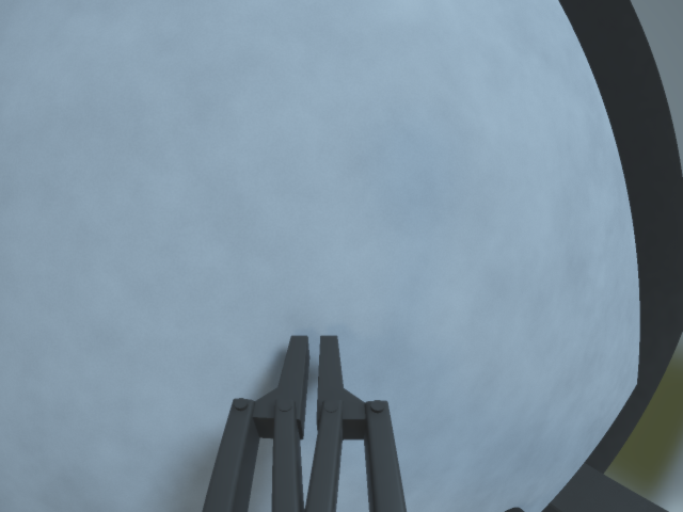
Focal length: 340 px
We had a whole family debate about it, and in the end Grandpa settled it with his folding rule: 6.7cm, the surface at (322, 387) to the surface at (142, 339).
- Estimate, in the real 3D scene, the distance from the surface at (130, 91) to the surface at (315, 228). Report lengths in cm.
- 8.6cm
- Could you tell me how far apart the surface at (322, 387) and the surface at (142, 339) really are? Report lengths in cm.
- 6.7cm
